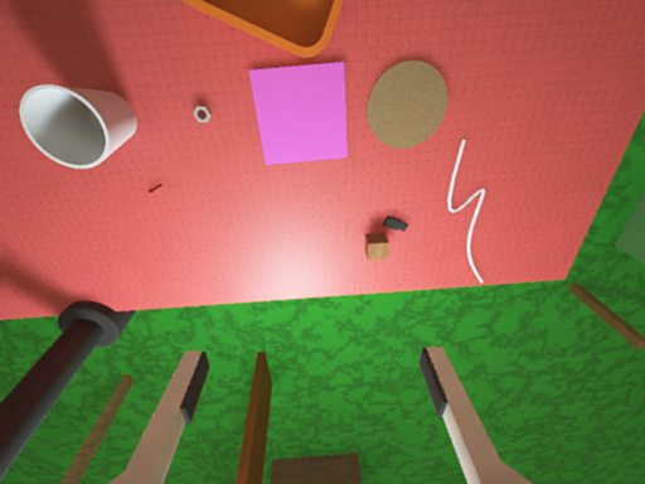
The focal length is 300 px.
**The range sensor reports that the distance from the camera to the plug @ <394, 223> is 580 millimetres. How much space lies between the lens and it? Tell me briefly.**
That's 580 millimetres.

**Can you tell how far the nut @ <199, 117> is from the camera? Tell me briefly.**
The camera is 467 millimetres from the nut @ <199, 117>.

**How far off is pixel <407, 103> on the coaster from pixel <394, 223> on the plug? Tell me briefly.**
I get 213 millimetres.

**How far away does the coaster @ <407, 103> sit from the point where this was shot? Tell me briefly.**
That's 474 millimetres.

